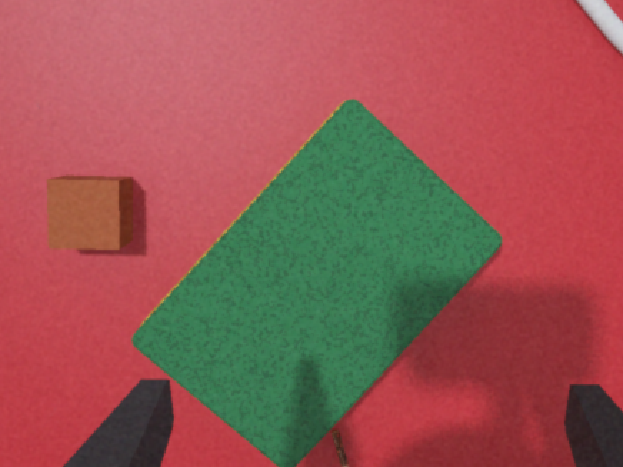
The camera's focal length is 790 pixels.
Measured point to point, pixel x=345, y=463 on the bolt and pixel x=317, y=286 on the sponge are 7.3 centimetres apart.
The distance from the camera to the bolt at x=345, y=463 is 27.7 centimetres.
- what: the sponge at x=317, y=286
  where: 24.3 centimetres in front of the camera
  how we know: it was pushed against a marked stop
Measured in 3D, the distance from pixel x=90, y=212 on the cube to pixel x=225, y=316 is 5.2 centimetres.
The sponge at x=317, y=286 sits 24.3 centimetres from the camera.
